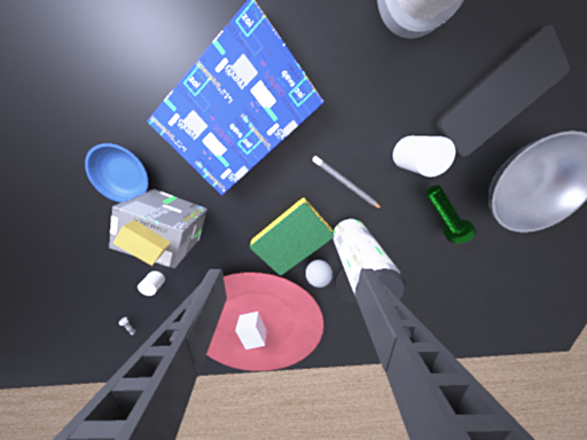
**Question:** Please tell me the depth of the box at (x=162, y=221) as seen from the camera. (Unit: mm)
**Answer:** Approx. 245 mm

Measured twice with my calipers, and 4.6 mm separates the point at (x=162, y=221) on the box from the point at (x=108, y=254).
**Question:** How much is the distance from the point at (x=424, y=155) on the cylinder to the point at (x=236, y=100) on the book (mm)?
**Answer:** Approx. 222 mm

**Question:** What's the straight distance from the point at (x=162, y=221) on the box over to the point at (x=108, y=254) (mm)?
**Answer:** It looks closer to 195 mm, so I'd double-check that 4.6 mm.

